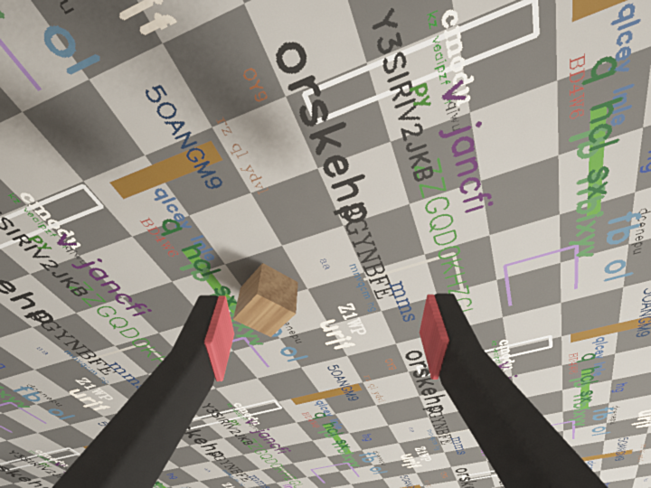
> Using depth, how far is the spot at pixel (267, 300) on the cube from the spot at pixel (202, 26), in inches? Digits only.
4
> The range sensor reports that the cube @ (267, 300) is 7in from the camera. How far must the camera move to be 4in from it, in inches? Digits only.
3
